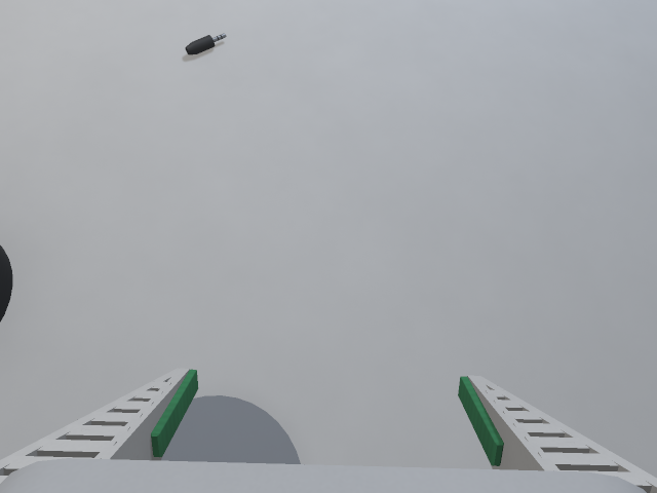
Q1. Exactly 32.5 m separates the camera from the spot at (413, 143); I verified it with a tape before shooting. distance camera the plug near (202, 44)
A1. 33.9cm

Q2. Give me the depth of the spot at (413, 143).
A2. I think there's been a mix-up: it looks like 32.5cm, not 32.5 m.

